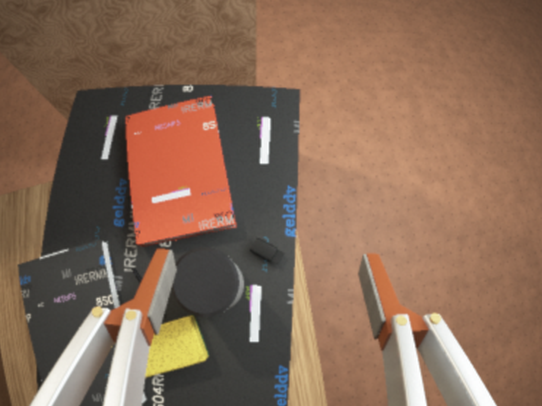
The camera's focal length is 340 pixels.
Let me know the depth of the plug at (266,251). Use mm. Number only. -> 443
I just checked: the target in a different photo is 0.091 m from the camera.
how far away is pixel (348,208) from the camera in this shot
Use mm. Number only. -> 1207
